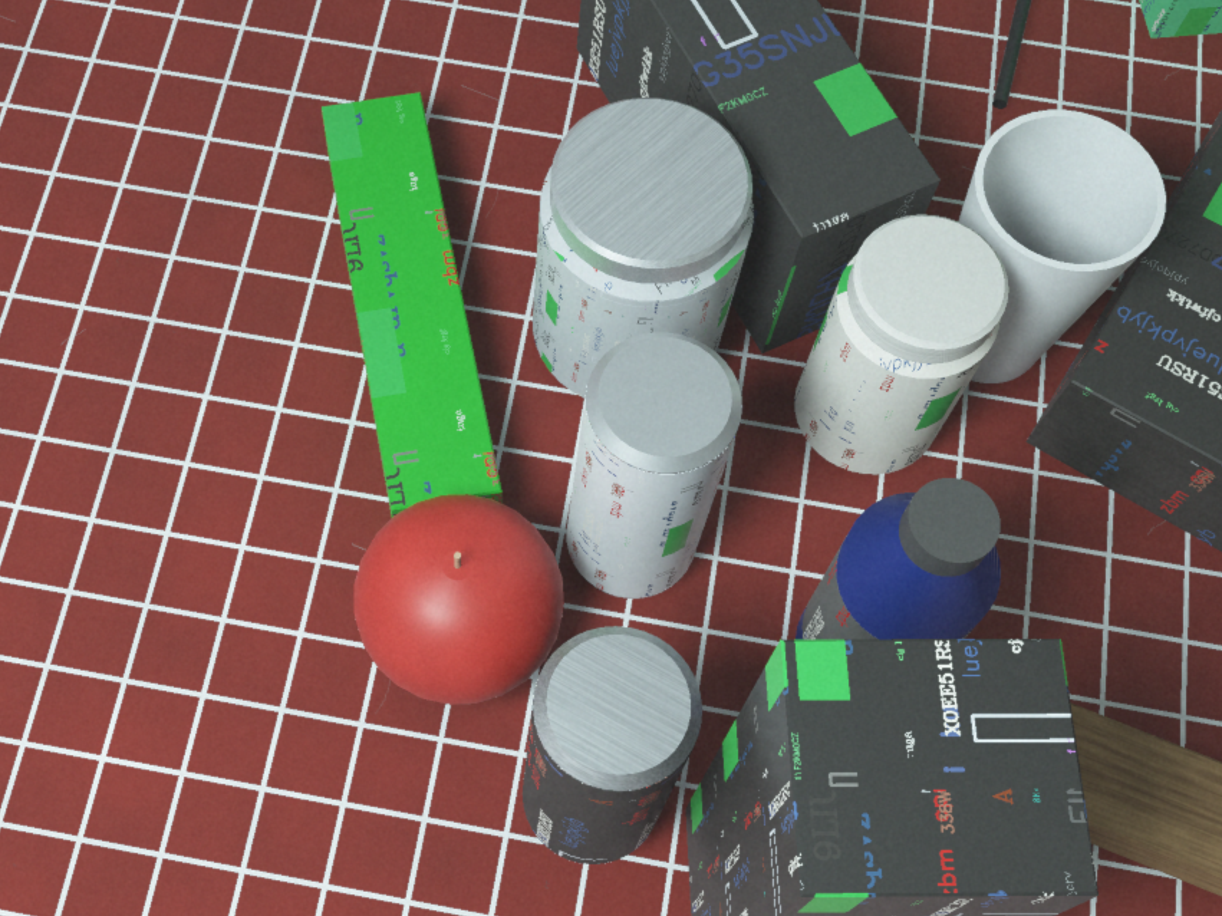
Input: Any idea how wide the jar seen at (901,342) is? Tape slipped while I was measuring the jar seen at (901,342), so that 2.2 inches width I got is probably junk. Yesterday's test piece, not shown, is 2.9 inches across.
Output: Approximately 2.3 inches
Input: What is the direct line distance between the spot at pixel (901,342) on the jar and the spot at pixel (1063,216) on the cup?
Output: Approximately 5.2 inches
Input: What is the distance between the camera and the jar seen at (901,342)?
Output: Approximately 22.9 inches
